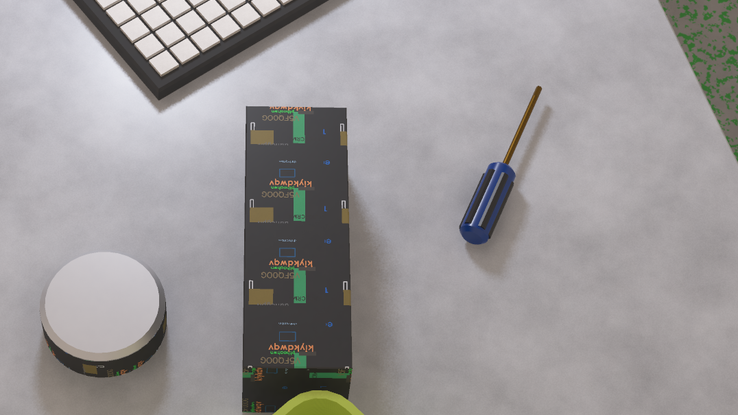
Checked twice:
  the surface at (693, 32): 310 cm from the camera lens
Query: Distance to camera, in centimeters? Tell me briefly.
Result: Based on your figure, 310 cm.
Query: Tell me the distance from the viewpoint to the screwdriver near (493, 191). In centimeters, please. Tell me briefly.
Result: 152.7 cm.
